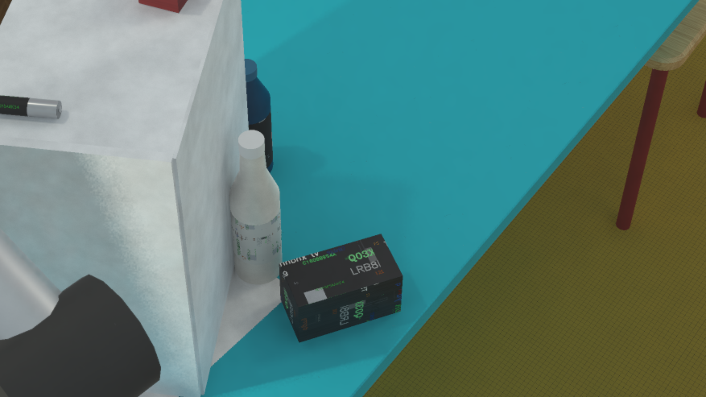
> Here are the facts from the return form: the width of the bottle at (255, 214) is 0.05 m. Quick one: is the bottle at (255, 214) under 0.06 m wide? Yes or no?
yes
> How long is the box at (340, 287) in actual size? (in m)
Along its longest axis, the box at (340, 287) measures 0.13 m.
